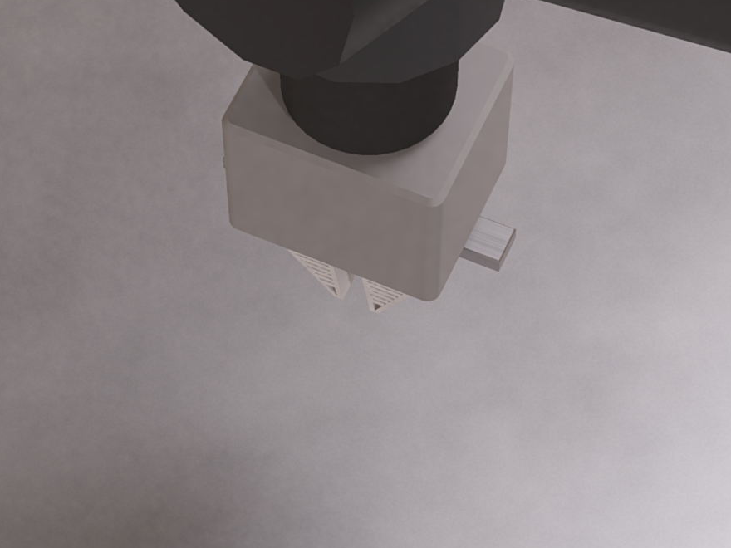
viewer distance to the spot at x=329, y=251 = 80 centimeters
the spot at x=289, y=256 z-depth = 97 centimeters
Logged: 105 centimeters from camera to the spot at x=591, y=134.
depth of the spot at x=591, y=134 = 105 centimeters
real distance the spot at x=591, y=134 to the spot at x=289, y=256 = 13 centimeters
